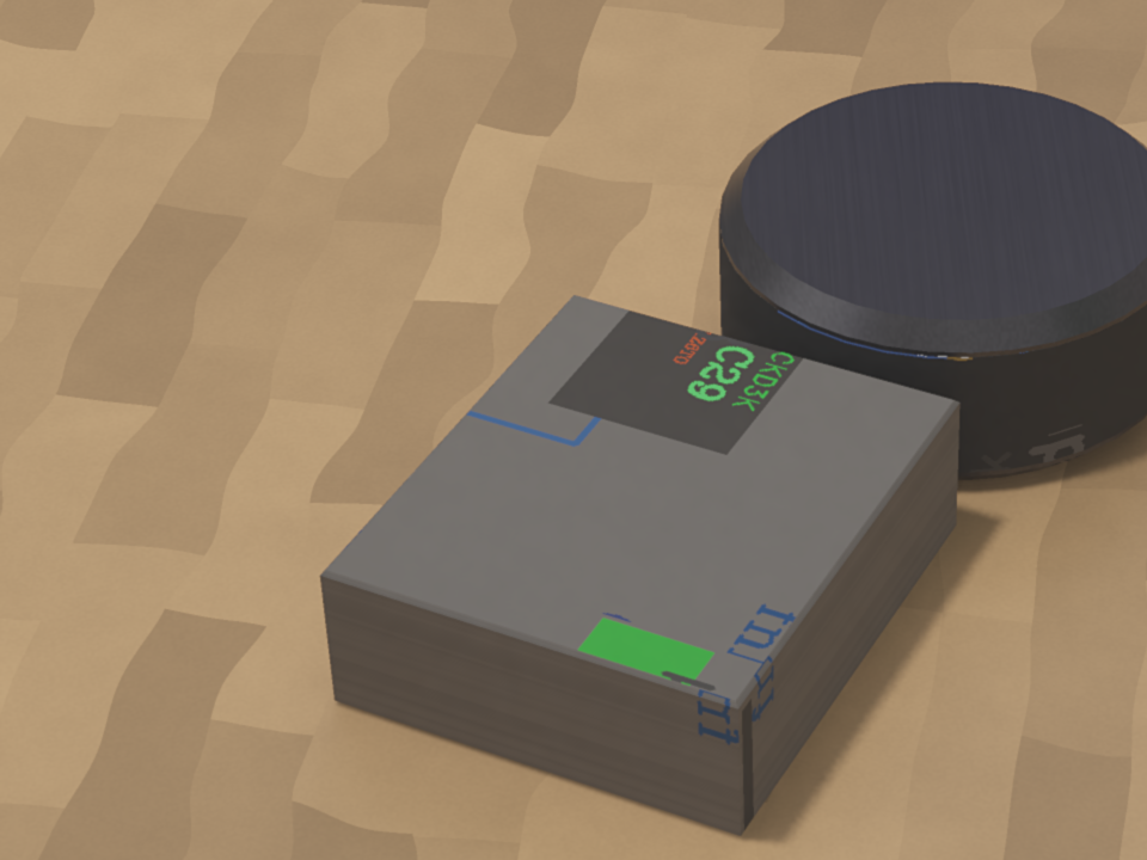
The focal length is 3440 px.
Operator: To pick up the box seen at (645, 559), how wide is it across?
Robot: 82 millimetres.
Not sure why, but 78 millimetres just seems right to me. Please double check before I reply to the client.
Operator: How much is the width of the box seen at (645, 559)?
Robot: 82 millimetres.
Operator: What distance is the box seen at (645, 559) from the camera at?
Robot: 549 millimetres.
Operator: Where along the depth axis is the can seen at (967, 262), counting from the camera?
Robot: 602 millimetres.
